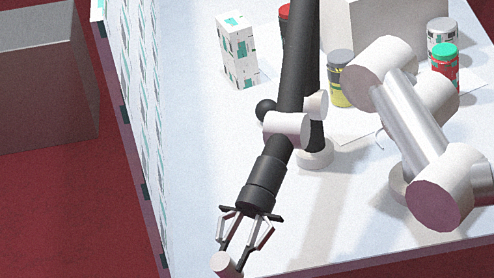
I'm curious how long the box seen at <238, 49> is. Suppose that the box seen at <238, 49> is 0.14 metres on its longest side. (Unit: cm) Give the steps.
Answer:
Real size = 14.0 cm, as given
Answer: 14.0 cm
